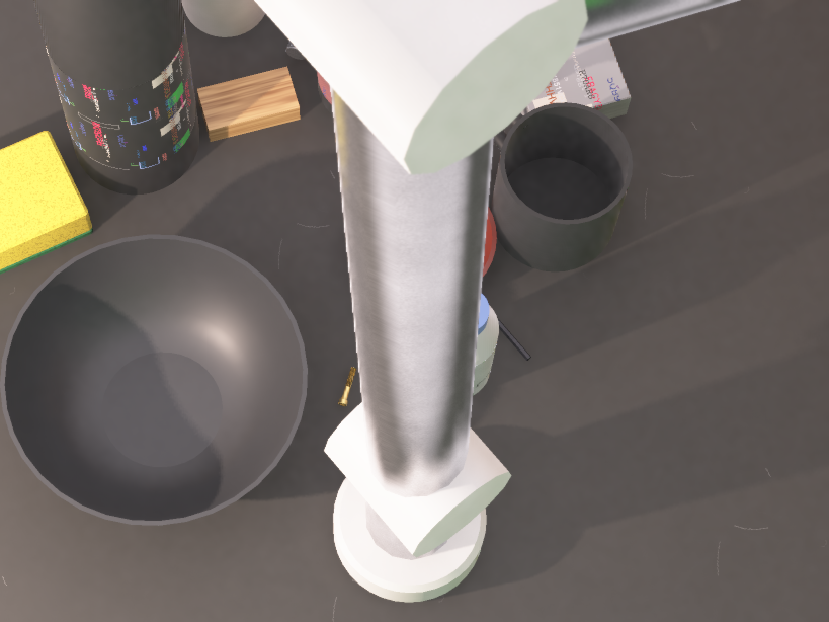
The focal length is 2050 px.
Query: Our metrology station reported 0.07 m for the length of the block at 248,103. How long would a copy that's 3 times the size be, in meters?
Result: 0.21 m.
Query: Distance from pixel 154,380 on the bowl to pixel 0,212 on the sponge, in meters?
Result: 0.16 m.
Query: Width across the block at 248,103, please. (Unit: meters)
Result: 0.04 m.
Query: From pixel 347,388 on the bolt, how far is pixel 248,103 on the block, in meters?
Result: 0.23 m.
